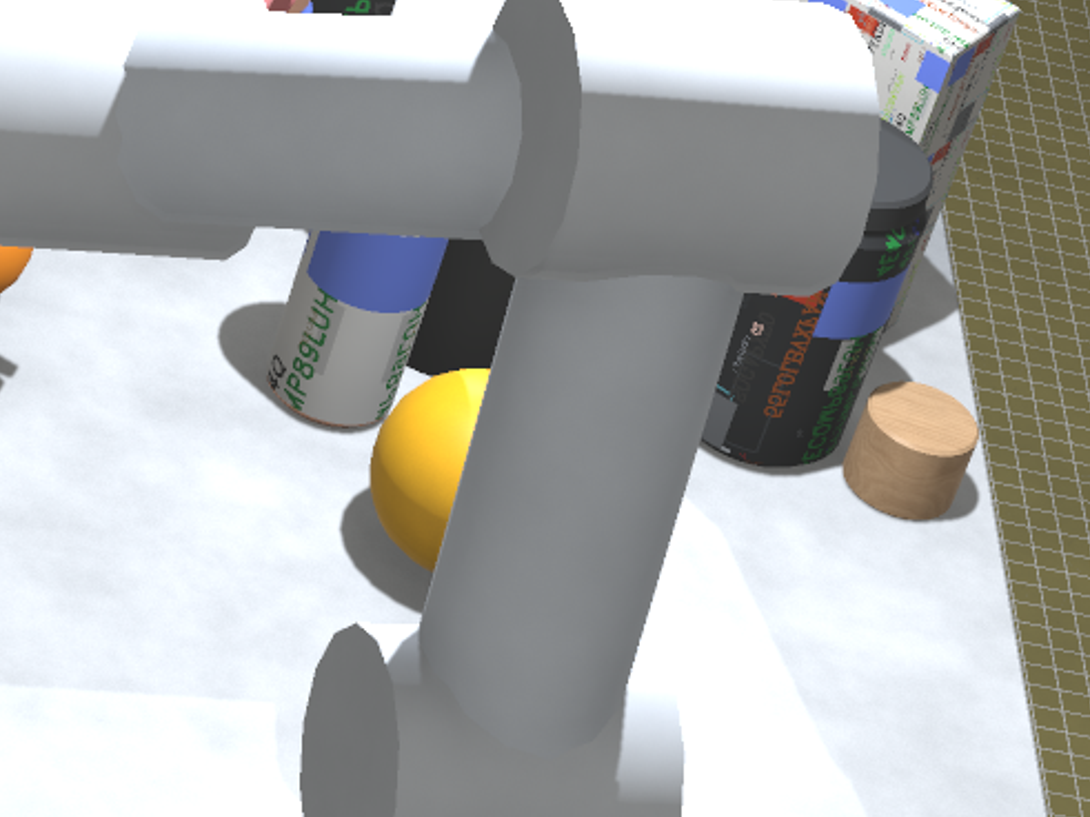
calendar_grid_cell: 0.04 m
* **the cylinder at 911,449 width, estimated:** 0.05 m.
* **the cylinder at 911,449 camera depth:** 2.35 m.
